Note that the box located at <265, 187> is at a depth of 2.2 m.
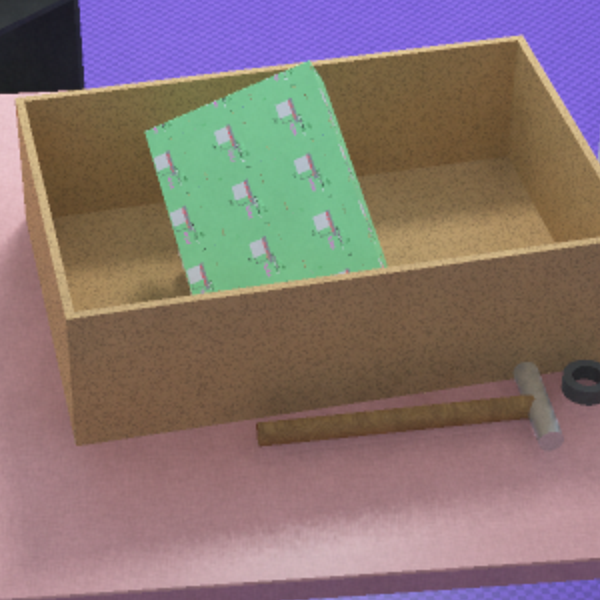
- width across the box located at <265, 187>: 0.2 m
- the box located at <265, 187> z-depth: 2.2 m
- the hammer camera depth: 2.12 m
